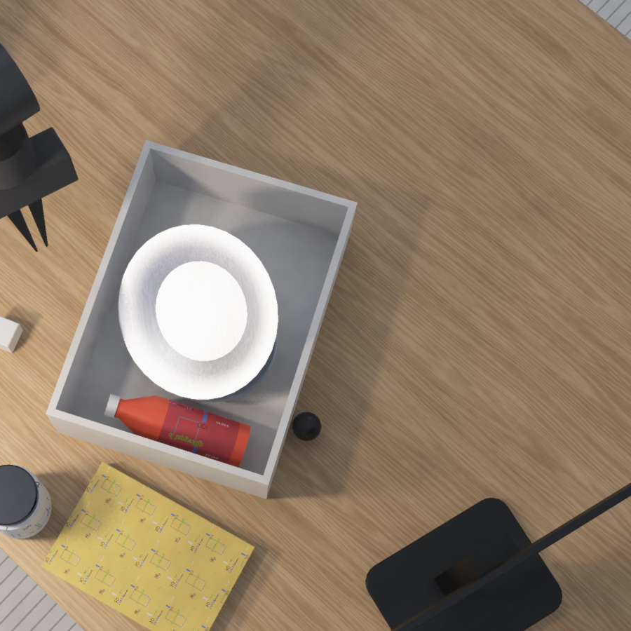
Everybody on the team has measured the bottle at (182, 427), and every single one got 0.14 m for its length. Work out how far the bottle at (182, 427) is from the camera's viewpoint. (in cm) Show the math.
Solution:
True span ≈ 14.0 cm, as given
Edges: (107, 402), (245, 447)
Span in pixels = √((245 - 107)² + (447 - 402)²) = 145 px
Focal length ≈ 1360 px
Depth = focal length · true span / span in pixels = 1360 · 14.0 / 145 = 131.3 cm
